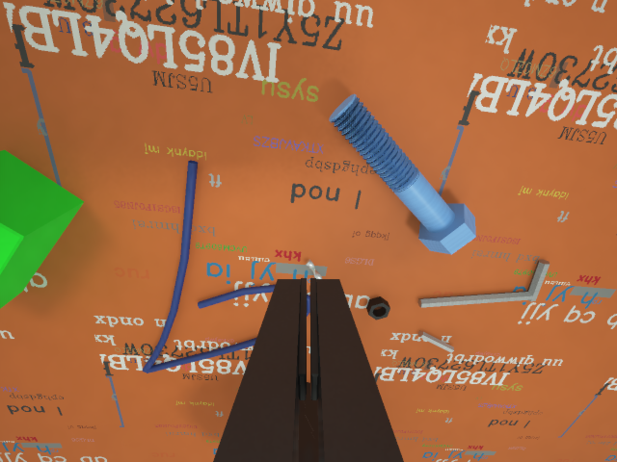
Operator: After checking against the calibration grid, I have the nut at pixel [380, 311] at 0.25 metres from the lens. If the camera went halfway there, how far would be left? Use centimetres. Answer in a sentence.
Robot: Going by the figure you gave, it's 12.5 cm.
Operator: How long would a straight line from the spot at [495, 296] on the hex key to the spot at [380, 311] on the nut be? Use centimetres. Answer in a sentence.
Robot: It comes to 9.5 cm.
